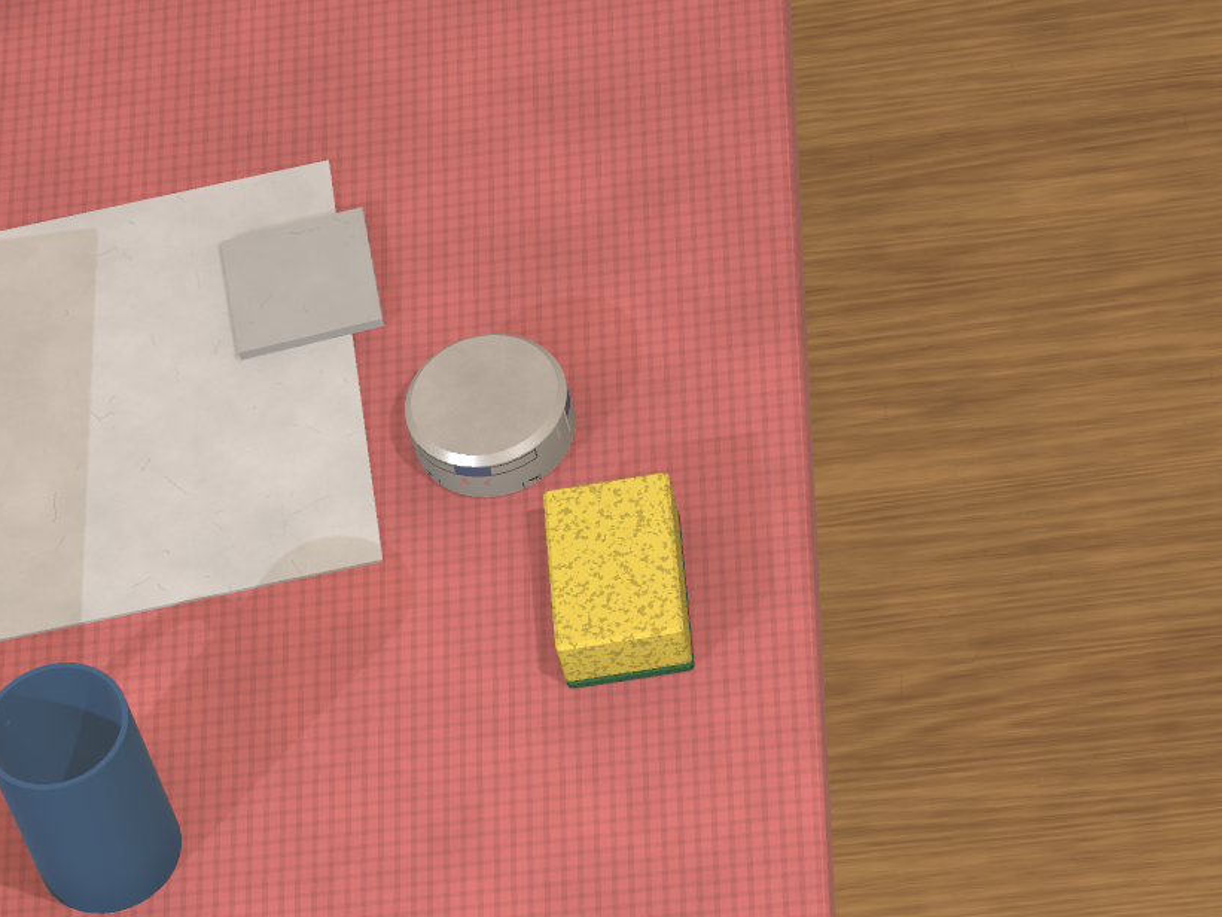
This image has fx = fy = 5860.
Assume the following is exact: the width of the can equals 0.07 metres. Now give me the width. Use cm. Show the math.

Actual size = 7.0 cm (given)
No estimate is needed, so the answer is 7.0 cm.
